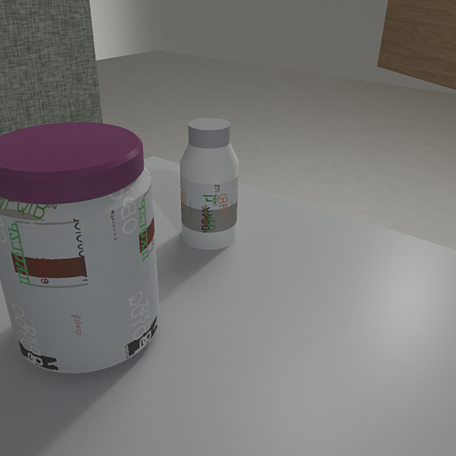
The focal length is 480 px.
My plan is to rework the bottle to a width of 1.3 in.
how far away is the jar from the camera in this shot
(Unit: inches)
8.3
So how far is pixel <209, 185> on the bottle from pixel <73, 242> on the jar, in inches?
5.7
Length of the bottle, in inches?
3.8
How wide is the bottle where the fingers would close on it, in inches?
1.6
